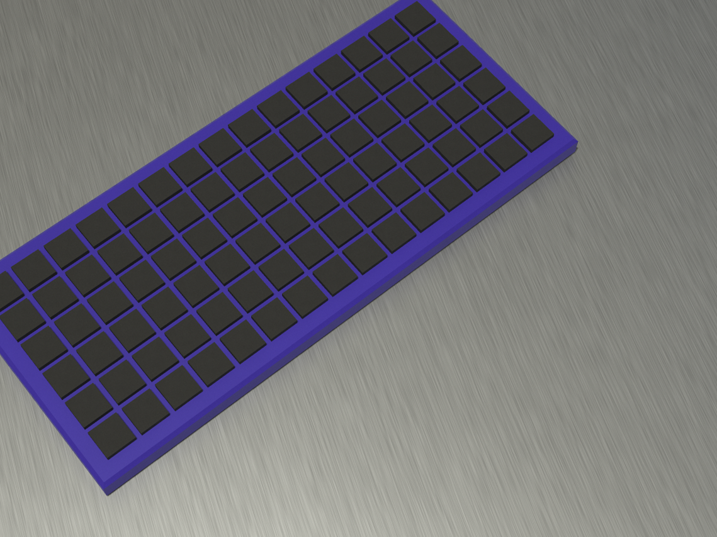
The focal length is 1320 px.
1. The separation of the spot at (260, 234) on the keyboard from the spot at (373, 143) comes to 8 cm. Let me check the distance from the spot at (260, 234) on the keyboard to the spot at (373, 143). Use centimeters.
8 centimetres
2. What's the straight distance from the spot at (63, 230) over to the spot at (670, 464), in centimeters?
31.7 centimetres
